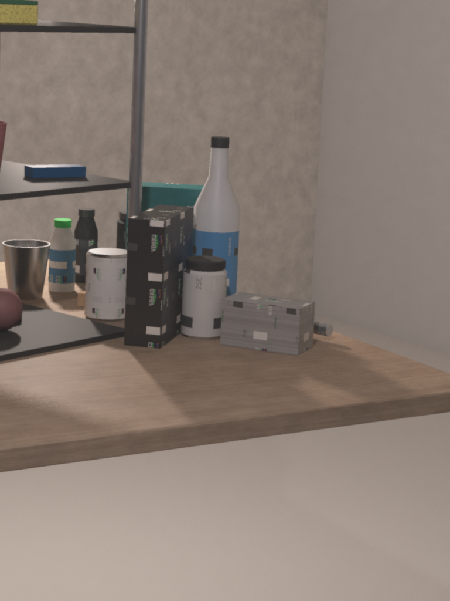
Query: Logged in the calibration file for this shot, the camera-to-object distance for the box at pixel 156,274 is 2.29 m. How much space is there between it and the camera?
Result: That's 2.29 m.
